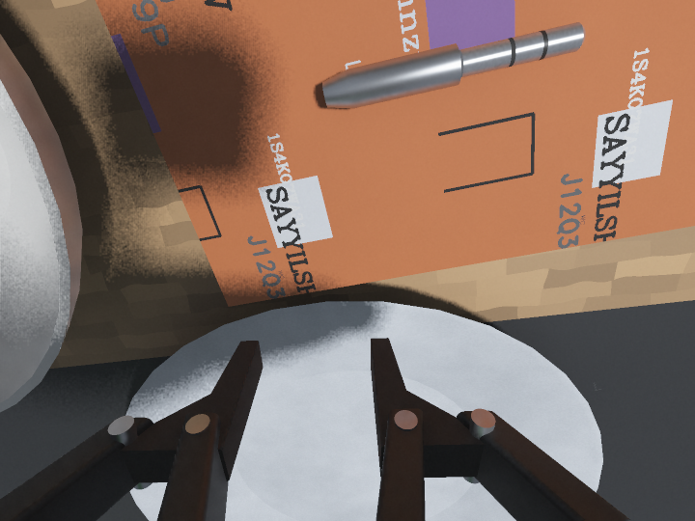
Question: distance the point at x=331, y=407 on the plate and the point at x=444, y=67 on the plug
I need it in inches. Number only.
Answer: 6.3

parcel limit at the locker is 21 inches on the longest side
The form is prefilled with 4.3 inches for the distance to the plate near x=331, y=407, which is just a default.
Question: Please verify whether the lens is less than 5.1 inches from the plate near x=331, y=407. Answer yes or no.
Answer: no

